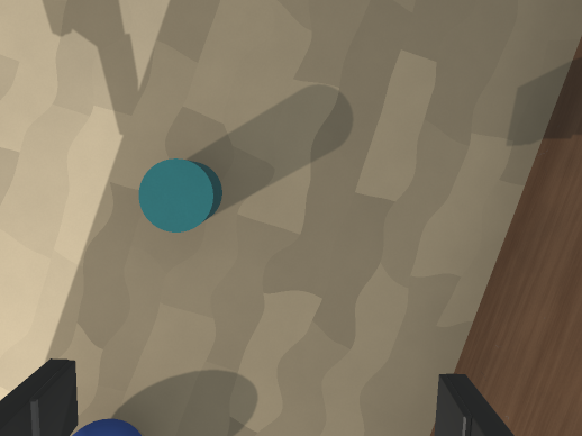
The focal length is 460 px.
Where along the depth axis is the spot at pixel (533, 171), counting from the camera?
It's roughly 0.24 m from the lens.
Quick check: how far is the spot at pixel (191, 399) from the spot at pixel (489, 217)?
Estimated: 0.19 m.
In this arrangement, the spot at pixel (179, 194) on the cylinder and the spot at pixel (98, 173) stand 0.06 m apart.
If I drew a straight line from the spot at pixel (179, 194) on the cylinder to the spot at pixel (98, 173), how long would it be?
Straight line: 0.06 m.
